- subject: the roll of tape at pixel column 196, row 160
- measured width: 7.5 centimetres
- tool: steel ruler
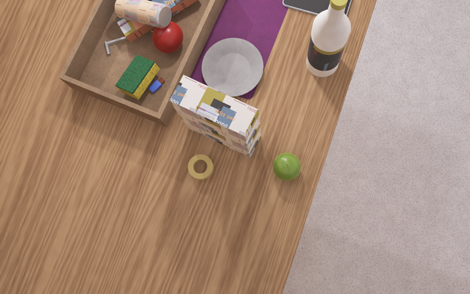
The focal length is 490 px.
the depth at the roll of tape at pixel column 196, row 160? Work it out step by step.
Actual span ≈ 7.5 cm (as stated)
Endpoints: (188, 167), (213, 167)
Apparent span = 213 - 188 = 25 px
Distance from the camera = focal length * actual span / apparent span = 490 * 7.5 / 25 = 147.0 cm
